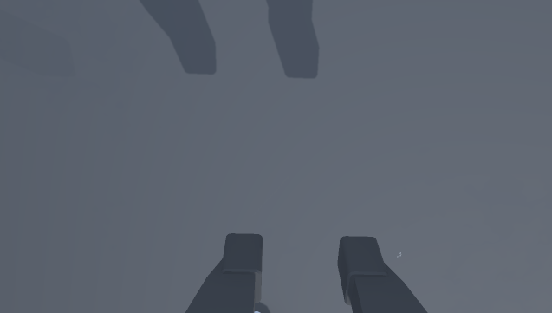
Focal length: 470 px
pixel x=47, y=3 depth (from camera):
14.7 centimeters
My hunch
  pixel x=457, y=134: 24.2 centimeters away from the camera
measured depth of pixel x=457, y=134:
16.4 centimeters
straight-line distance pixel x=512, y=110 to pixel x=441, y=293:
8 centimeters
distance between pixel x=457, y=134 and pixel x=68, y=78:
13.5 centimeters
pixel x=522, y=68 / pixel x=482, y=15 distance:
2.3 centimeters
